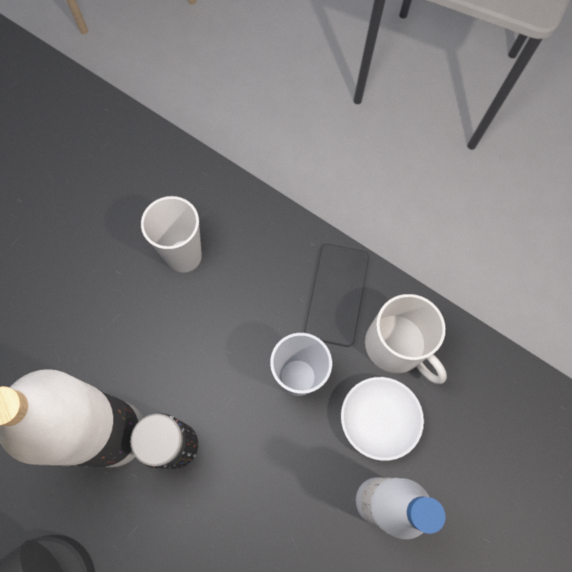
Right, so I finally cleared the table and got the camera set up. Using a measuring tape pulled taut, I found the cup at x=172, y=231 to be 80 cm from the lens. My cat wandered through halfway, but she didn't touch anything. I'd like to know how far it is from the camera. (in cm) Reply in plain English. Using the given value, 80 cm.
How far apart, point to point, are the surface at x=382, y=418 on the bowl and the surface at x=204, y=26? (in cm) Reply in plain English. I get 164.7 cm.
